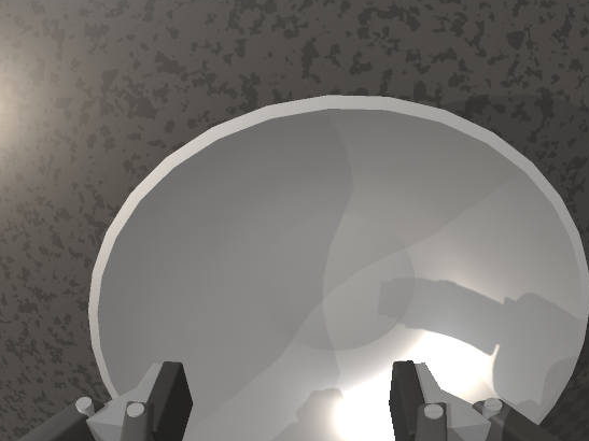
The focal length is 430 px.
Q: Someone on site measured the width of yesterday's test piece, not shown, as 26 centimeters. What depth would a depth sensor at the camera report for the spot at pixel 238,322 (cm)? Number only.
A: 17.1
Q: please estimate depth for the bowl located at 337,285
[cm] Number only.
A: 16.7
